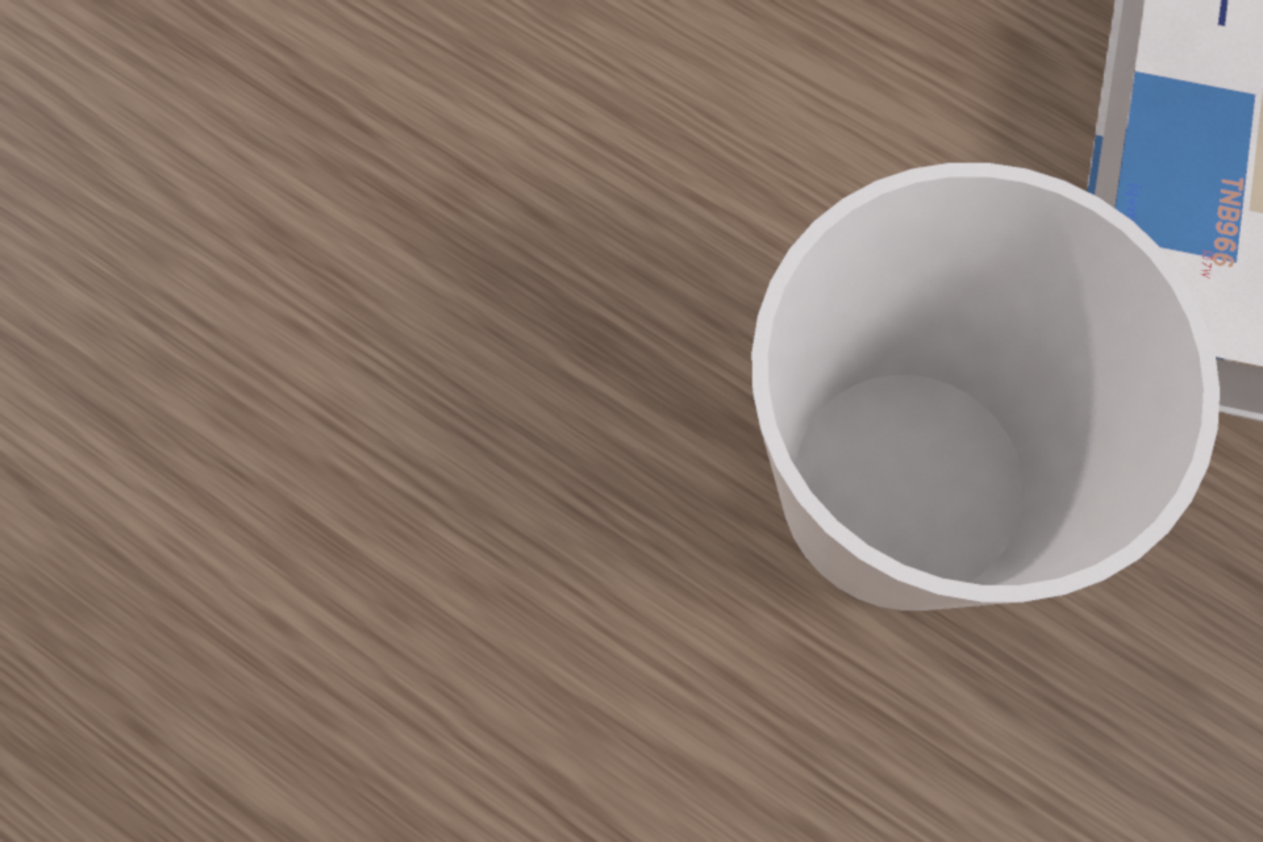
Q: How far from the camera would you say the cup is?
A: 0.345 metres.
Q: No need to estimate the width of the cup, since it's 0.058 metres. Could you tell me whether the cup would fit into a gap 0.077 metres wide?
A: Yes.
